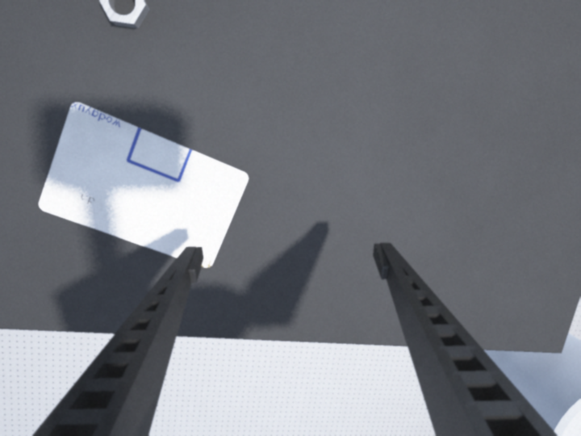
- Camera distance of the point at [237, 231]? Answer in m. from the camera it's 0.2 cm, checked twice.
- That 0.2 cm doesn't fit this picture. I'd estimate 0.196 m.
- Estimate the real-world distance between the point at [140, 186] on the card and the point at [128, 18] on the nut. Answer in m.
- 0.073 m
